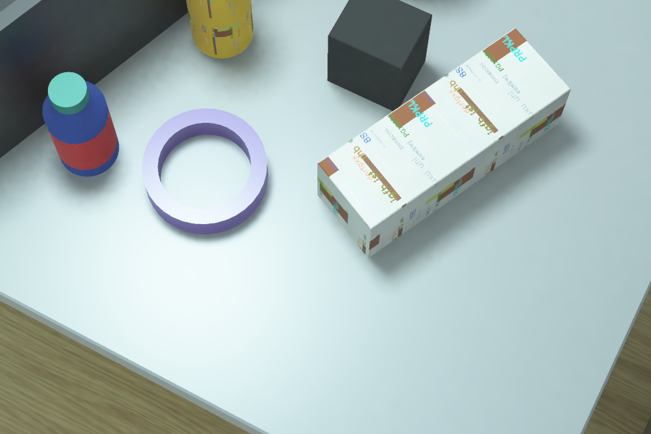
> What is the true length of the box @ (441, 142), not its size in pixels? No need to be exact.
21 cm
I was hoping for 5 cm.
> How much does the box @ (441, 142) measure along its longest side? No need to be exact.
21 cm
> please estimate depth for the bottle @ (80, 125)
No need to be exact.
111 cm
